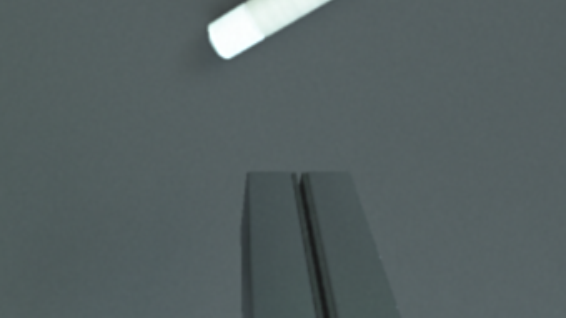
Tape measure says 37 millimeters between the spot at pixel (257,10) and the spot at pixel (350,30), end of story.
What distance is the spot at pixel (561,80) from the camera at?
207 millimeters
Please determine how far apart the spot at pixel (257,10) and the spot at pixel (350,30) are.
37 millimeters
